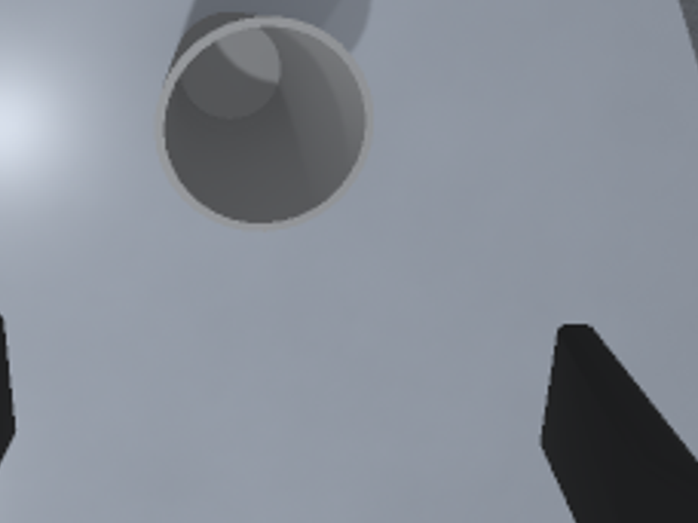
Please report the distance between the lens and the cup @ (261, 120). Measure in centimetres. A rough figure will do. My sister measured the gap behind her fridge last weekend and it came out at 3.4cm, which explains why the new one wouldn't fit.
Around 34cm.
